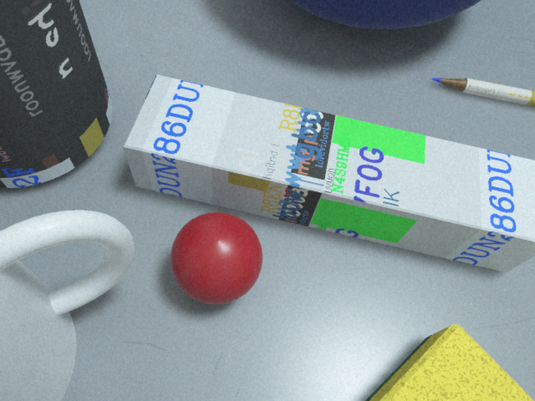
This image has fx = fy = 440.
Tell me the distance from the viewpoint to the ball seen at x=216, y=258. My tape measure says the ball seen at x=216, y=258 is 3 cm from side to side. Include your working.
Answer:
True size = 3.0 cm, as given
Edge pixels: (173, 243), (259, 272)
Size in pixels = √((259 - 173)² + (272 - 243)²) = 91 px
Distance = focal length · true size / size in pixels = 440 · 3.0 / 91 = 14.5 cm
